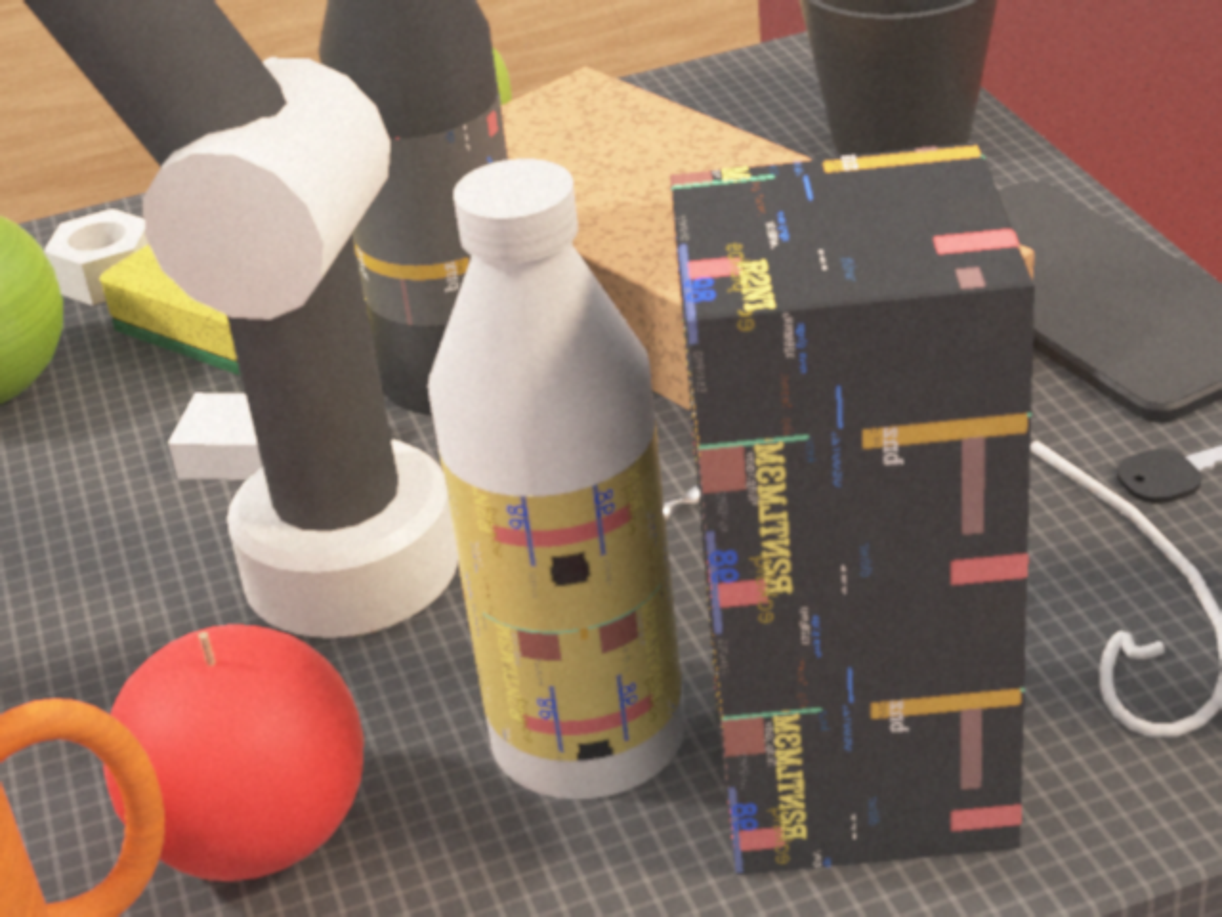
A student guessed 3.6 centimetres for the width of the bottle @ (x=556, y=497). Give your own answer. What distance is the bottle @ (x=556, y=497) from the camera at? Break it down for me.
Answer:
Real size ≈ 5.7 cm
Edge pixels: (448, 490), (659, 467)
Size in the image = √((659 - 448)² + (490 - 467)²) = 212 px
Focal length ≈ 2100 px
Depth = focal length × real size / size in the image = 2100 × 5.7 / 212 = 56.5 cm
